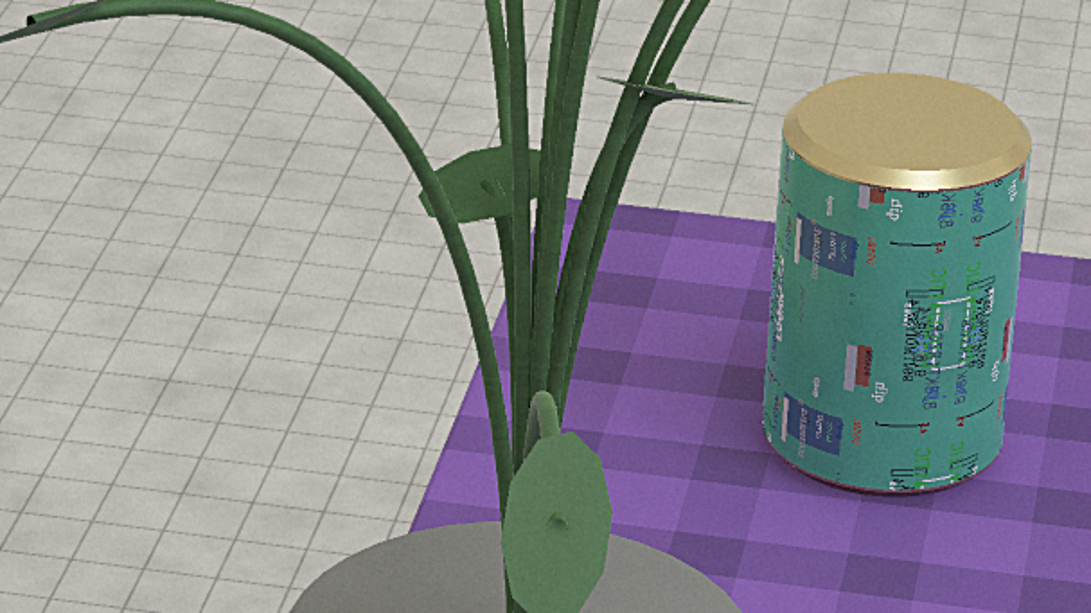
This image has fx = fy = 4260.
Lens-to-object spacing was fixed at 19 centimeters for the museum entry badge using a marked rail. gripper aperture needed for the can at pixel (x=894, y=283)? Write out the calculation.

Distance ≈ 126.9 cm
Edges: (774, 274), (1015, 294)
Size in the image = √((1015 - 774)² + (294 - 274)²) = 242 px
Physical size = distance · size in the image / focal length = 126.9 · 242 / 4260 = 7.2 cm
